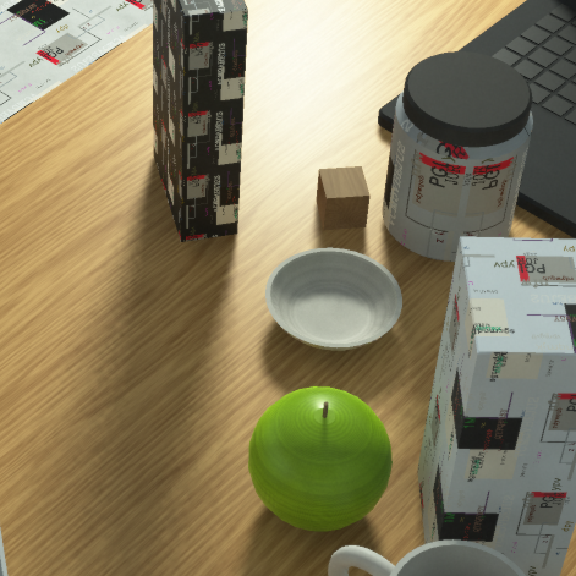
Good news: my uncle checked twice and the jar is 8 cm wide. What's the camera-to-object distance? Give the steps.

True size = 8.0 cm (from the question)
Endpoints: (392, 143), (523, 169)
Size in pixels = sqrt((523 - 392)^2 + (169 - 143)^2) = 134 px
Focal length ≈ 1590 px
Distance = focal length * true size / size in pixels = 1590 * 8.0 / 134 = 94.9 cm
